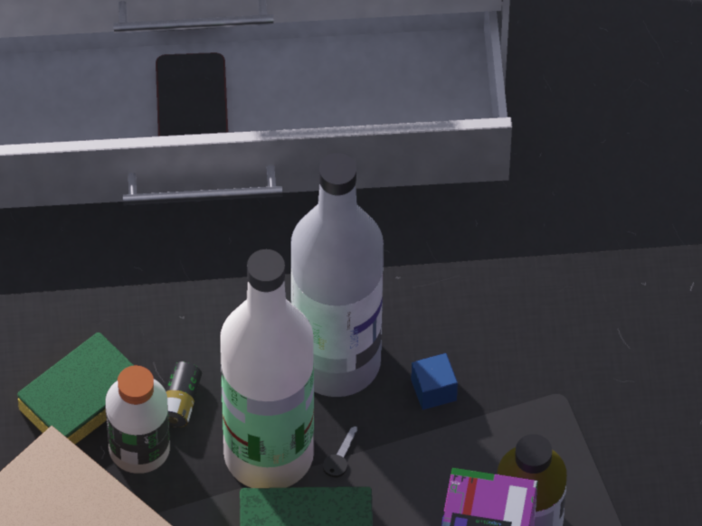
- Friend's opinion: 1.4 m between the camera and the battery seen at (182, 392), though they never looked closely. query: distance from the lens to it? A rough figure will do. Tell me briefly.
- It's about 4.4 m away.
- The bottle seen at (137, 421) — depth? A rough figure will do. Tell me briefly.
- Close to 4.3 m.
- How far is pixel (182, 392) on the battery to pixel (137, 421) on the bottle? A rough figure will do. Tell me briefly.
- 0.1 m or so.
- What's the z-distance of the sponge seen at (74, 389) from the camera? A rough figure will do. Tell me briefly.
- It's roughly 4.4 m from the lens.
